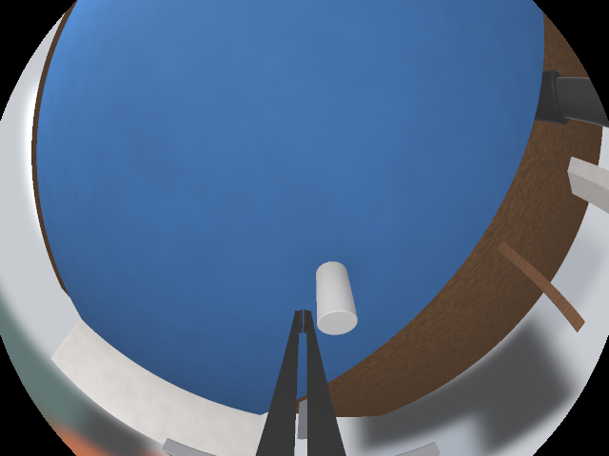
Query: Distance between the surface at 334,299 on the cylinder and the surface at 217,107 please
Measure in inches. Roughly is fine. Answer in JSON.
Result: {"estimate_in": 7}
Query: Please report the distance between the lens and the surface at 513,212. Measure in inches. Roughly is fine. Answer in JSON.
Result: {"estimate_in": 41}
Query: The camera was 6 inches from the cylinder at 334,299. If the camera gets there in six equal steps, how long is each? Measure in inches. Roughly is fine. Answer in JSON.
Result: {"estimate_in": 1}
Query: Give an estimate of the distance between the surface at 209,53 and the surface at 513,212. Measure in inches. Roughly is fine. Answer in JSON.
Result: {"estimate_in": 84}
